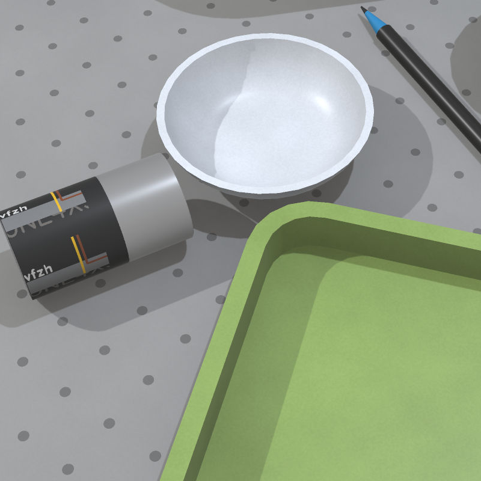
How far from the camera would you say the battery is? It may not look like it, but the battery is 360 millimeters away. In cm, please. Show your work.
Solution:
Distance = 36.0 cm (your figure)
So the depth is 36.0 cm.
